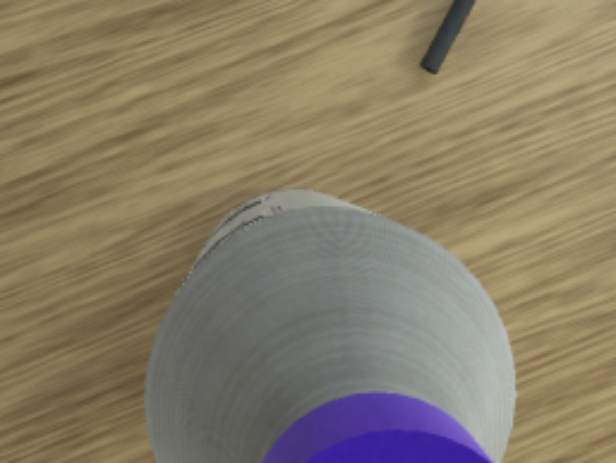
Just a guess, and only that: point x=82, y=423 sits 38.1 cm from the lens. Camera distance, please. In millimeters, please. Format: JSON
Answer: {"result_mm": 272}
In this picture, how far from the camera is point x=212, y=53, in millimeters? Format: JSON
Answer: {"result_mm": 265}
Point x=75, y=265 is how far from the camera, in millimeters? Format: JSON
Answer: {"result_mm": 267}
